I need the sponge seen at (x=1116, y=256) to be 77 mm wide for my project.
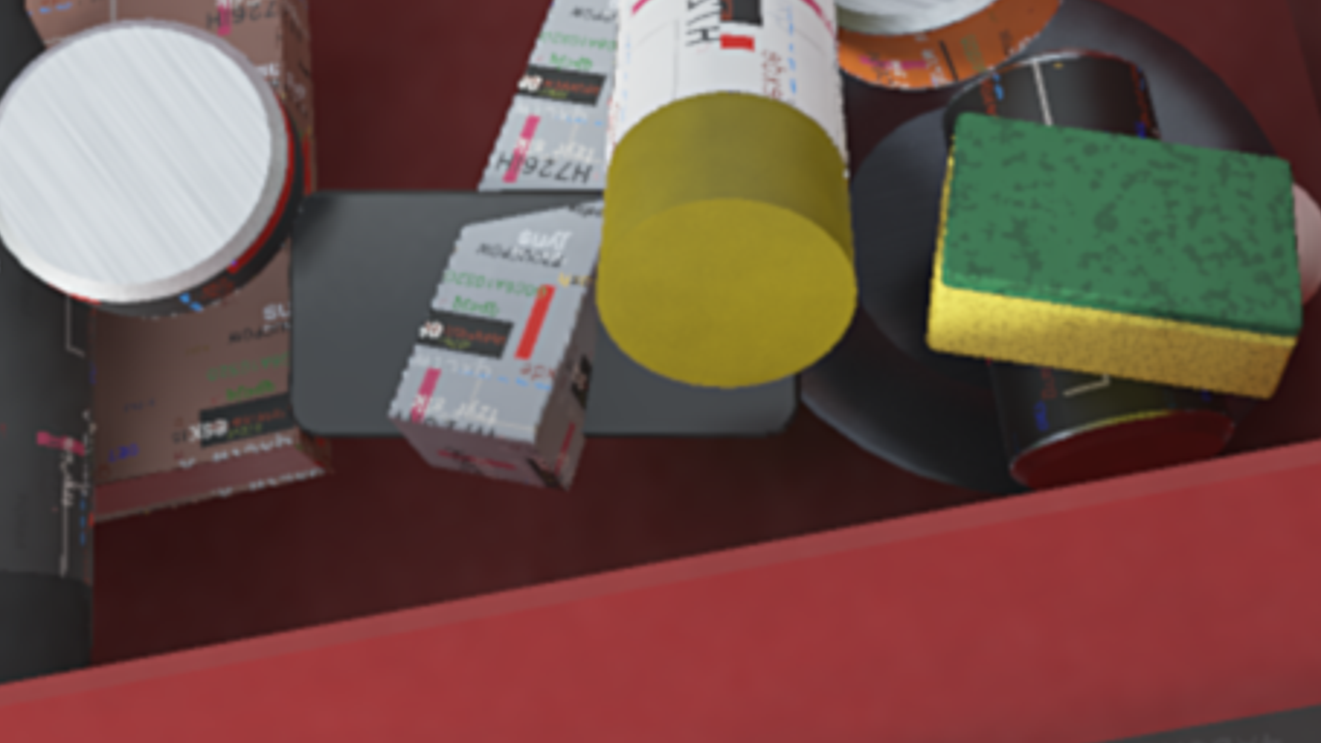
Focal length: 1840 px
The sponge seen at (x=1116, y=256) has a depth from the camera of 453 mm.
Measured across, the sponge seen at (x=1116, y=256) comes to 63 mm.
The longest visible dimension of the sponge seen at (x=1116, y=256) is 90 mm.
